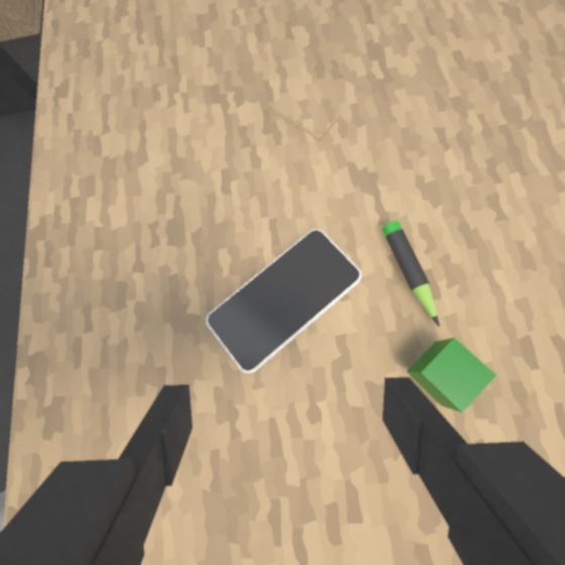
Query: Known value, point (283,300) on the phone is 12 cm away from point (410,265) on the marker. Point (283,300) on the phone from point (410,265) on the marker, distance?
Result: 12 cm.
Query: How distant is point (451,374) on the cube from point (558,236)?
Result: 18.4 cm.
